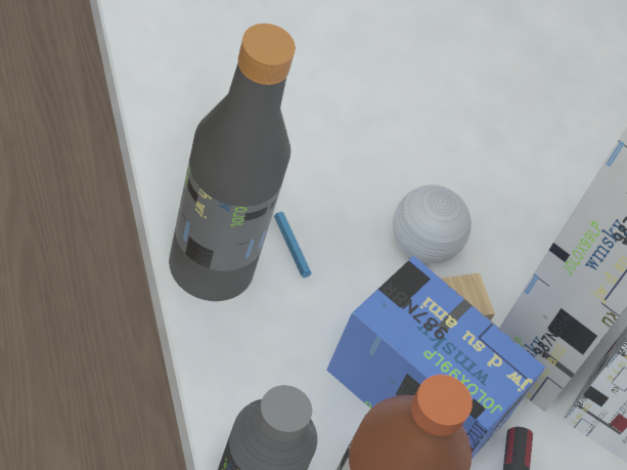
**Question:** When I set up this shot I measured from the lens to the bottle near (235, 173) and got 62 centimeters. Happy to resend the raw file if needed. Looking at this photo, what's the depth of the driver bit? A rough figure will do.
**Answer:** 73 centimeters.

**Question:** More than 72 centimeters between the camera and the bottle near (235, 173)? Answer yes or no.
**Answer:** No.

